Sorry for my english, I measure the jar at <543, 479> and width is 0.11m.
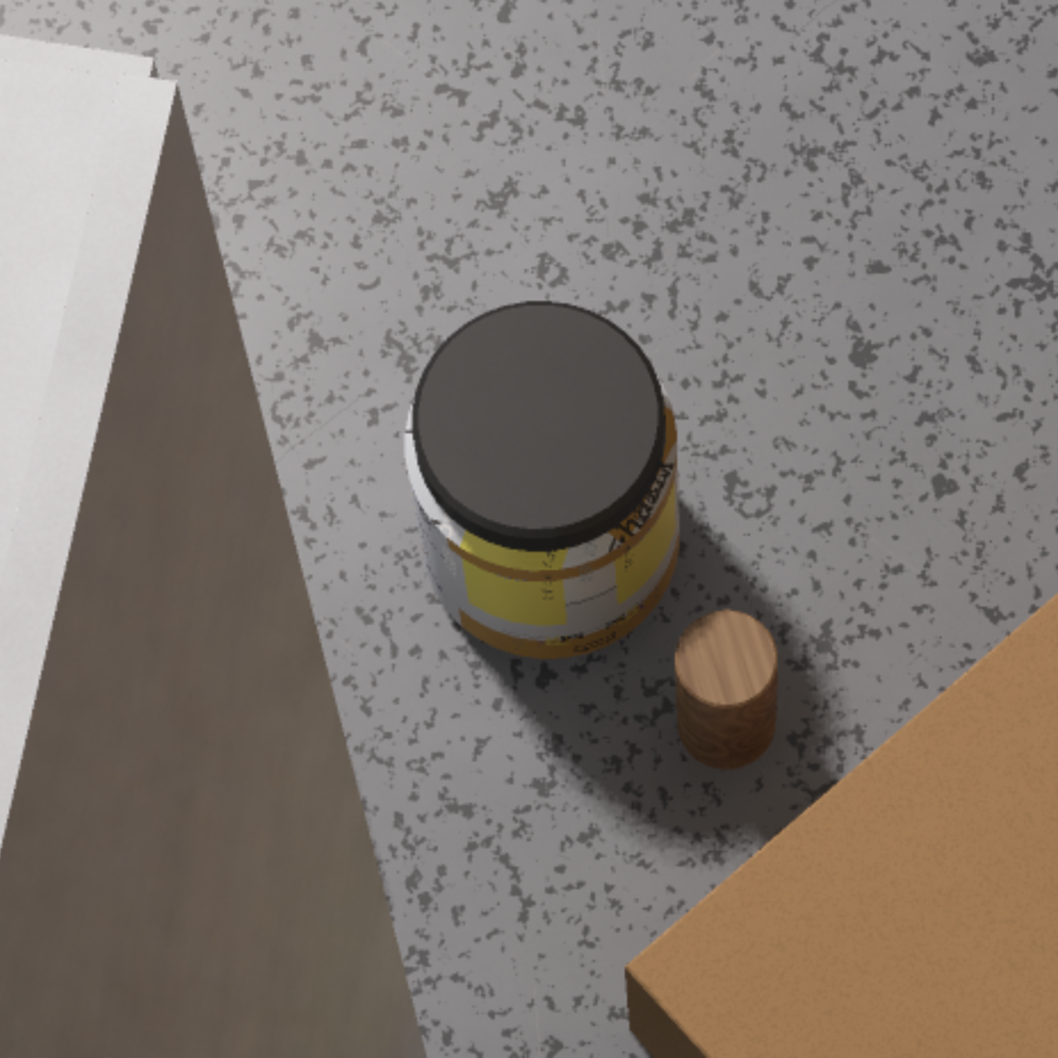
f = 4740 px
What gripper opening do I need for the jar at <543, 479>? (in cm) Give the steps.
Actual size = 11.0 cm (from the question)
Answer: 11.0 cm
